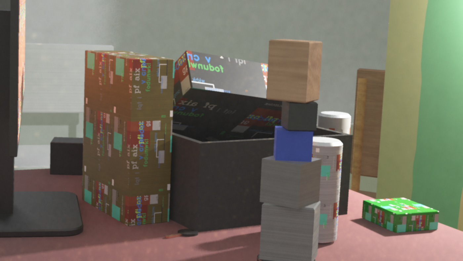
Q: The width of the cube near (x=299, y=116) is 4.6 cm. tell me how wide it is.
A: 4.6 cm.
